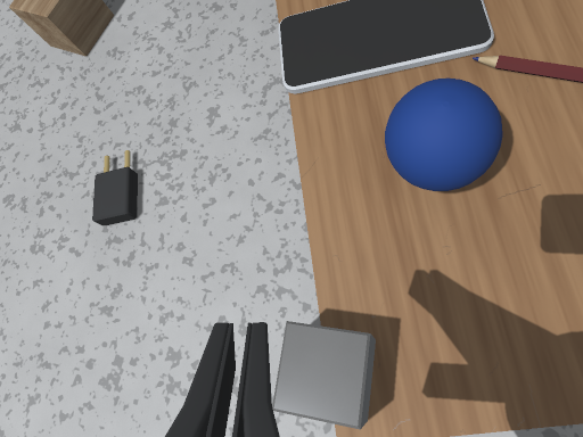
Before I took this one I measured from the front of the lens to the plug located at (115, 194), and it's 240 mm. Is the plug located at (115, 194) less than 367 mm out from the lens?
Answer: Yes
